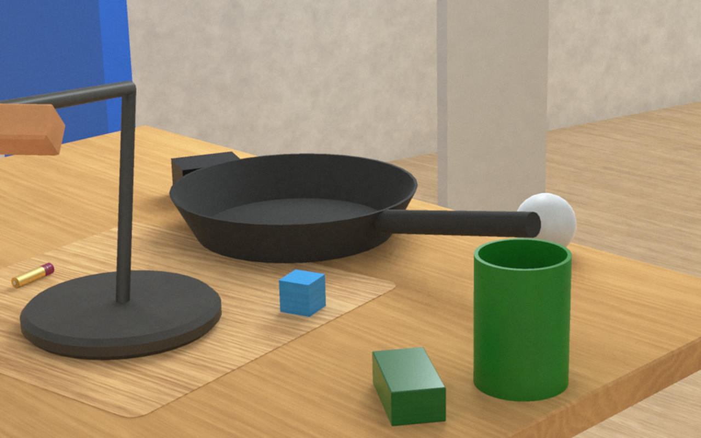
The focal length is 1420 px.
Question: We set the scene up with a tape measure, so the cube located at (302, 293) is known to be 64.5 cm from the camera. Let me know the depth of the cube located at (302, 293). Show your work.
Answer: Depth = 64.5 cm (from the question)
So the depth is 64.5 cm.
